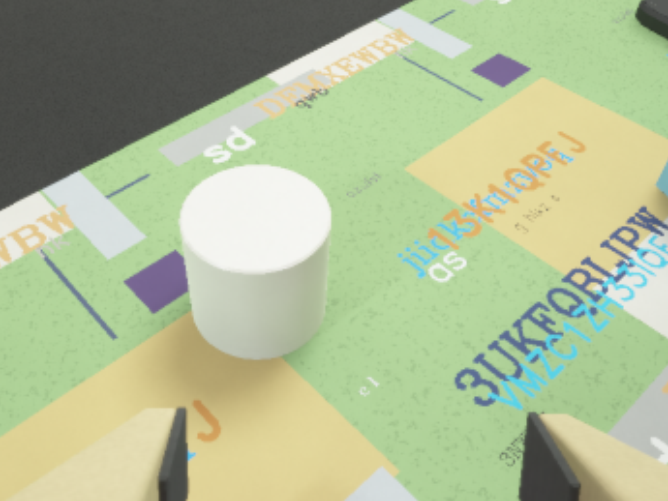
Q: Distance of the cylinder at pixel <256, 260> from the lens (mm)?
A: Looks like 163mm.
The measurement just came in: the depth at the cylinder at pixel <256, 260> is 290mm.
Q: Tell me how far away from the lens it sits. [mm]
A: Using the given value, 290mm.
